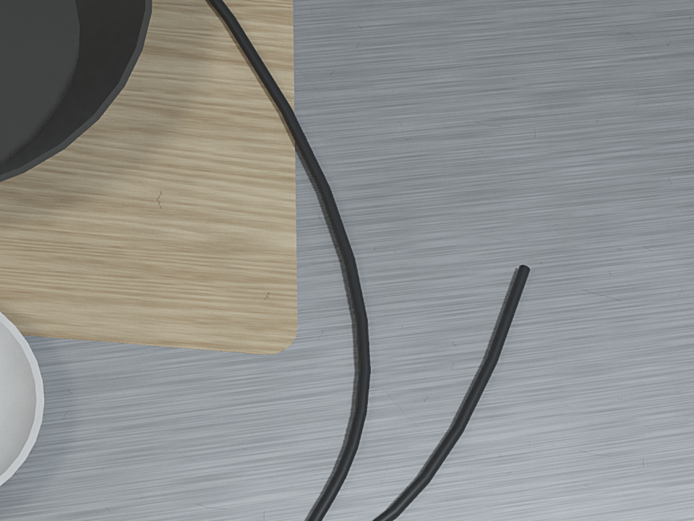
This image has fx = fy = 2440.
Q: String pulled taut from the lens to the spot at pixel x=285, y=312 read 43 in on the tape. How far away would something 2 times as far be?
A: 86 in
